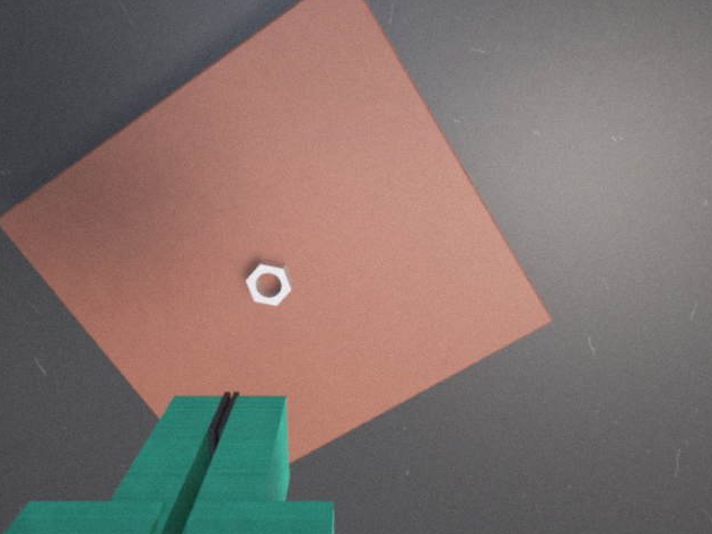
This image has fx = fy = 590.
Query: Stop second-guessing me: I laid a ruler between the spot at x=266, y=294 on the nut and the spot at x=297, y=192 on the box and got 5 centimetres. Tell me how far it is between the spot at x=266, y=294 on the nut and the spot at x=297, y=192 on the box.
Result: 5 centimetres
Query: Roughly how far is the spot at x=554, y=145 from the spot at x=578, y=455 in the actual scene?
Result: 18 centimetres
